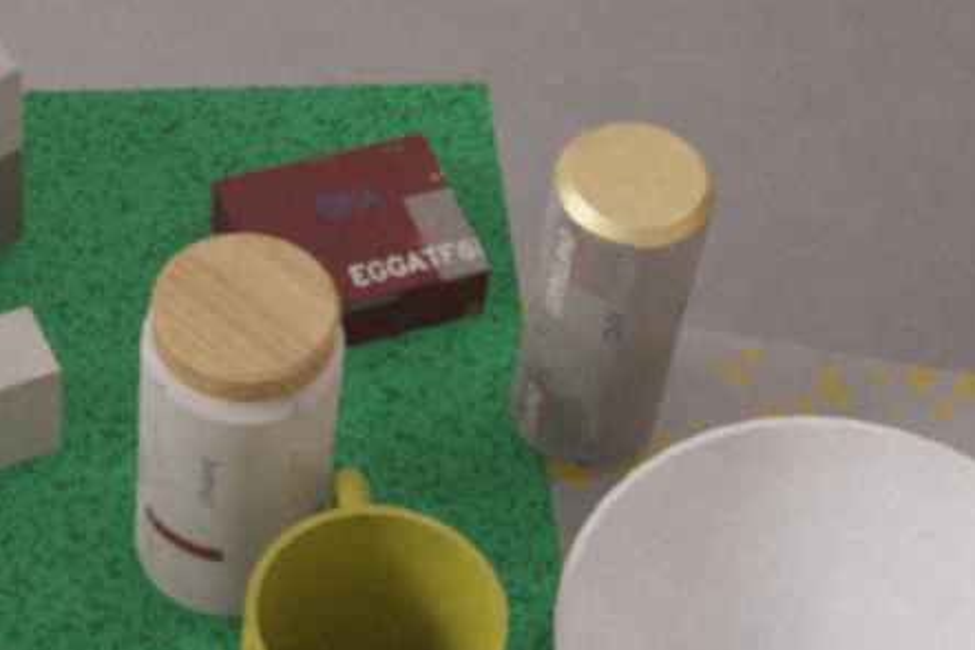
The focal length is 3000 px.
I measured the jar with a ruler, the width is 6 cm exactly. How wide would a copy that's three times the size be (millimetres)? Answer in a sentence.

It works out to 180 mm.

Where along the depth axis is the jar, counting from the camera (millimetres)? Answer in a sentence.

The distance from the camera to the jar is 901 mm.

